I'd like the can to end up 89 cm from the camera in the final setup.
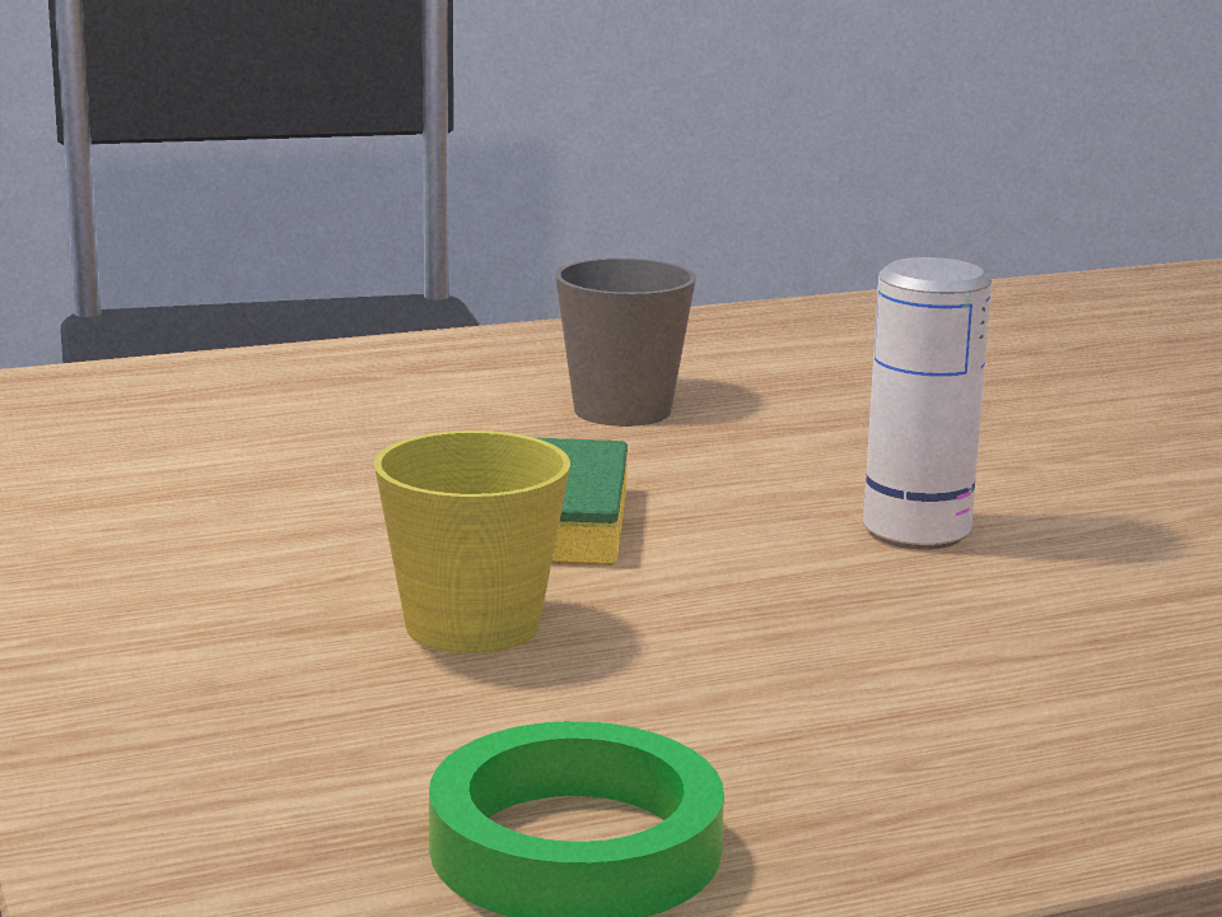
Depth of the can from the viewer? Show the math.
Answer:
Actual size ≈ 5.2 cm
Endpoints: (871, 399), (980, 407)
Size in pixels = sqrt((980 - 871)^2 + (407 - 399)^2) = 109 px
Focal length ≈ 2160 px
Distance from the camera = focal length * actual size / size in pixels = 2160 * 5.2 / 109 = 103.0 cm
